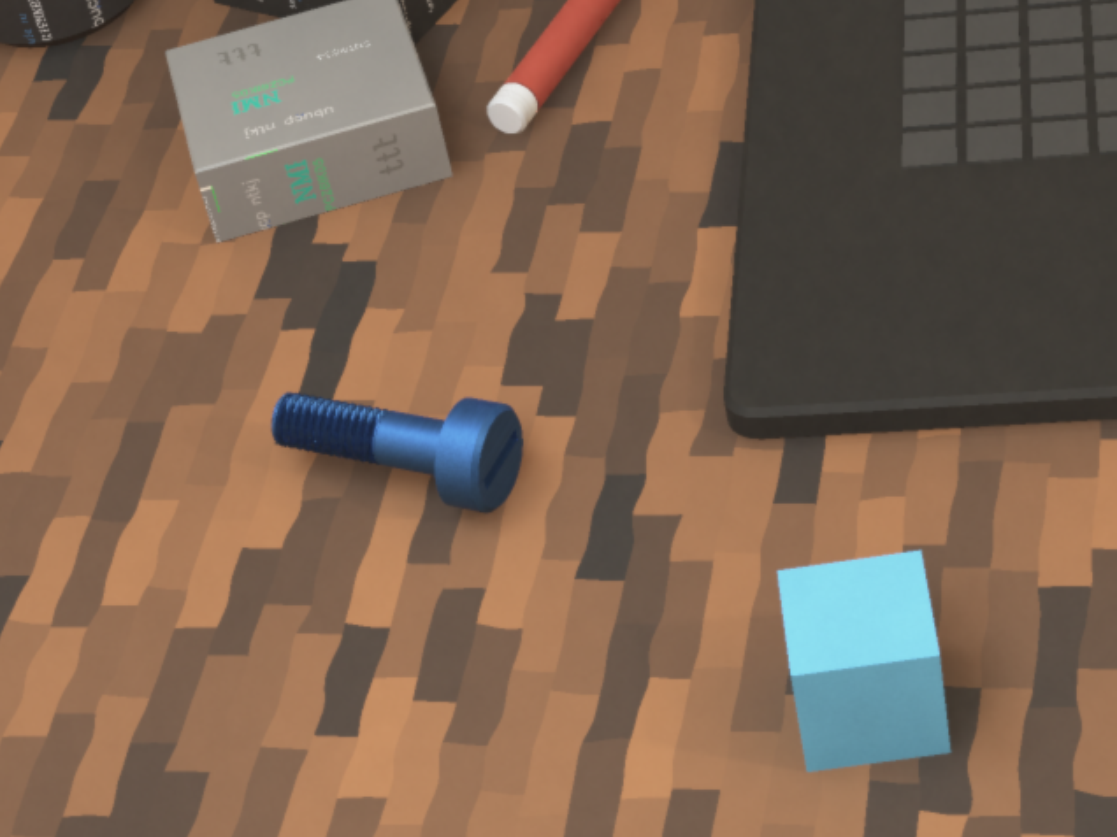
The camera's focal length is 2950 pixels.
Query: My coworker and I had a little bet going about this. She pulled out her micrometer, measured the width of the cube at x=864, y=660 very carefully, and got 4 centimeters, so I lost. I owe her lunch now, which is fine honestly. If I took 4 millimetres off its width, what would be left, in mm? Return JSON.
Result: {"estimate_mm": 36}
